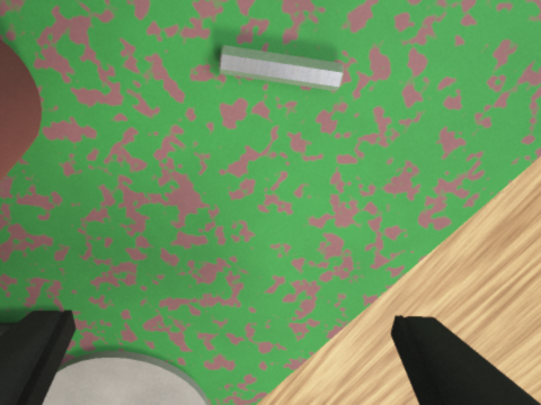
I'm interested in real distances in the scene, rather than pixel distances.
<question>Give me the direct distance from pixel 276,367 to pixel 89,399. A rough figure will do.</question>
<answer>A string stretched from pixel 276,367 to pixel 89,399 would measure 9 centimeters.</answer>
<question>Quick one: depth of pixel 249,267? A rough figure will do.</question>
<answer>The camera depth at pixel 249,267 is 17 centimeters.</answer>
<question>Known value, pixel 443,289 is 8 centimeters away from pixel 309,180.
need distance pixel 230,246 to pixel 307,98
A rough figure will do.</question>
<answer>A string stretched from pixel 230,246 to pixel 307,98 would measure 7 centimeters.</answer>
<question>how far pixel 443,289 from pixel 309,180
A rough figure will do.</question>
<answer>A straight line from pixel 443,289 to pixel 309,180 would be 8 centimeters long.</answer>
